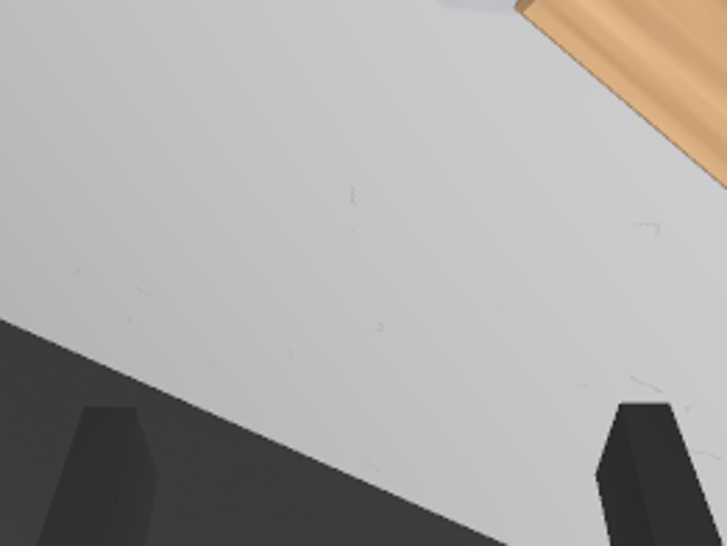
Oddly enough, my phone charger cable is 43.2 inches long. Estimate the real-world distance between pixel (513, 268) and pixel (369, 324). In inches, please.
2.7 inches

